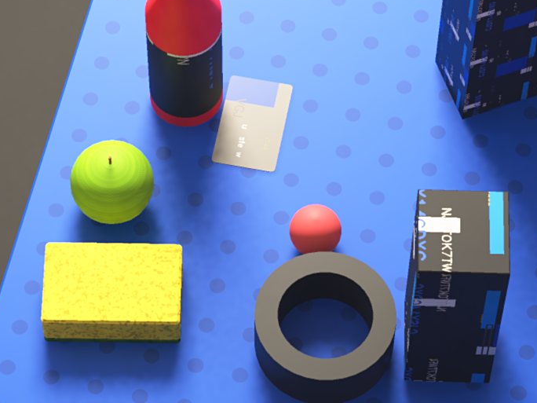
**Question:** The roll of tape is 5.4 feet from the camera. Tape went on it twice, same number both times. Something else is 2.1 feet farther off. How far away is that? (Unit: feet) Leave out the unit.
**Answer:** 7.5

